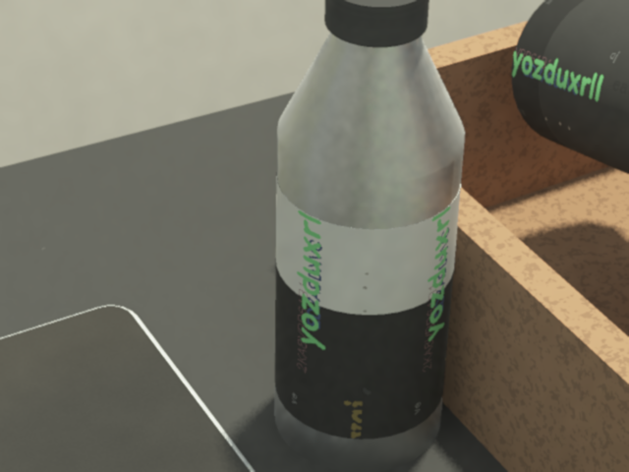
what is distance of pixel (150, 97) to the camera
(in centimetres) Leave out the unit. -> 118.7
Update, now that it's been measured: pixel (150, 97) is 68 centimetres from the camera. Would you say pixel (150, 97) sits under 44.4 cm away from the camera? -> No.
